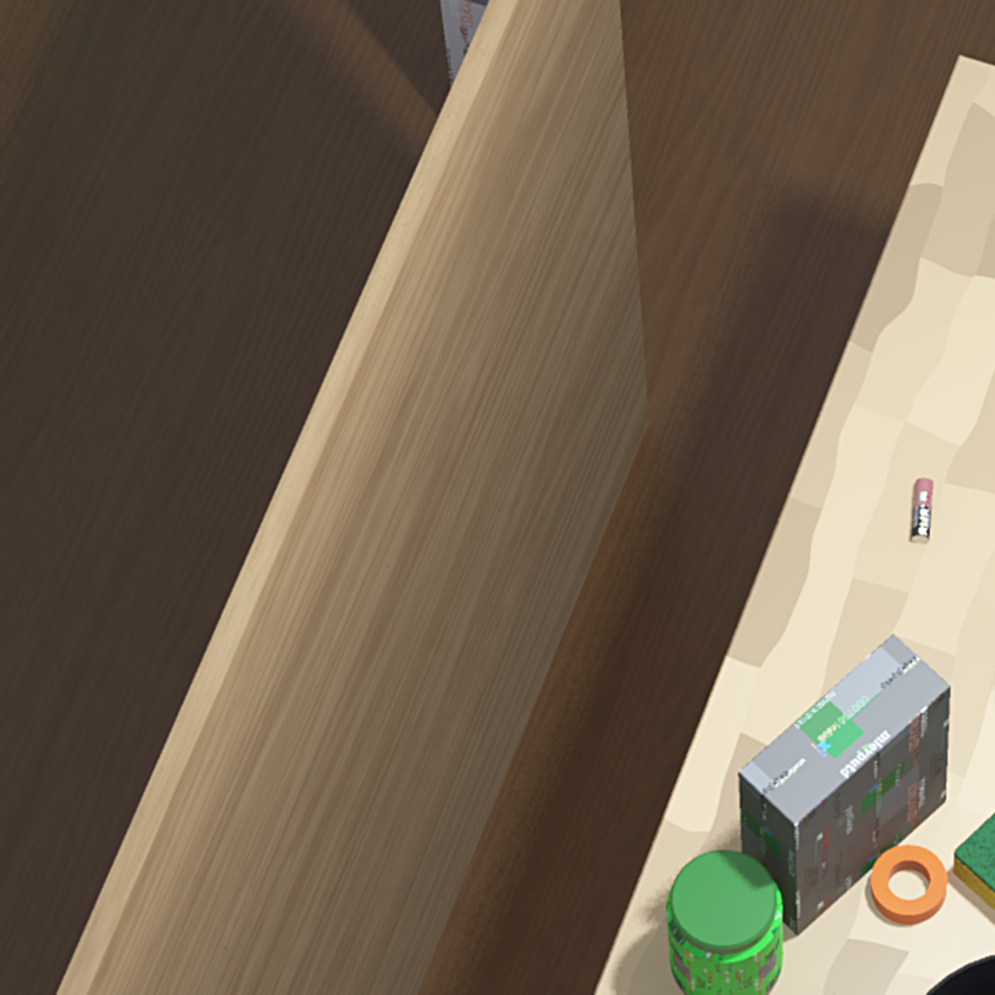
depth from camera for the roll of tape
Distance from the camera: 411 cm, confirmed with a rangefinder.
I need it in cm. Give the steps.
Distance ≈ 411.0 cm, as given
Answer: 411.0 cm
